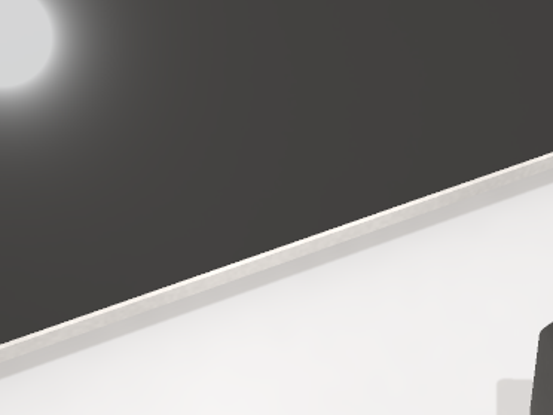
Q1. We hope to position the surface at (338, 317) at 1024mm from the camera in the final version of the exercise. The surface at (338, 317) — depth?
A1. 126mm

